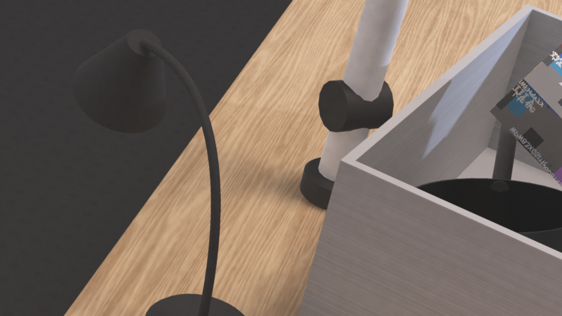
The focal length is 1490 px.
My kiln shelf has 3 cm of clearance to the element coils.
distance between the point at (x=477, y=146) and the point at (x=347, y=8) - 48 cm.
